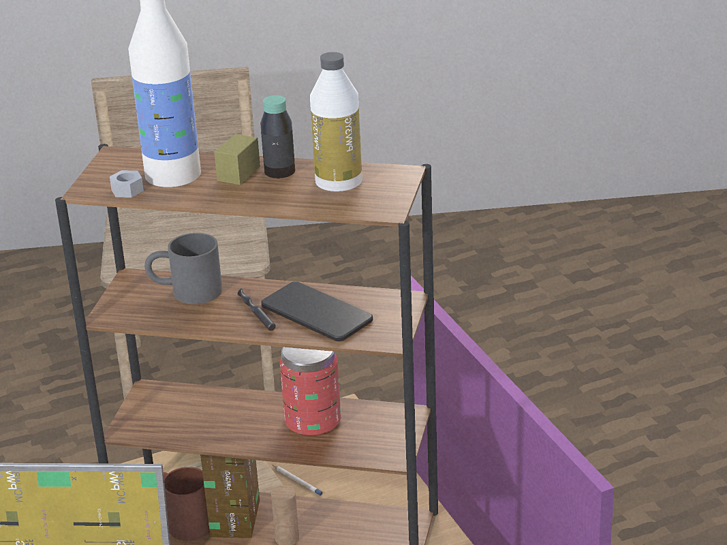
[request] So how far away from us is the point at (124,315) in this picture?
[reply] Roughly 214 cm.
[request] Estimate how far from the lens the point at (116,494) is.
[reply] Roughly 221 cm.
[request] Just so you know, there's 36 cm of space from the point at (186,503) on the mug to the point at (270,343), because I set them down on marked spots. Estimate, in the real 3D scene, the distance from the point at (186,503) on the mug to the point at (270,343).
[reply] 36 cm.
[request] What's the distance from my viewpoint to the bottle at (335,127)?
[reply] Roughly 192 cm.
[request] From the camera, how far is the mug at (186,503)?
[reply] Roughly 225 cm.
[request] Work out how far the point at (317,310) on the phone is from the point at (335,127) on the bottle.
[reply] Roughly 28 cm.
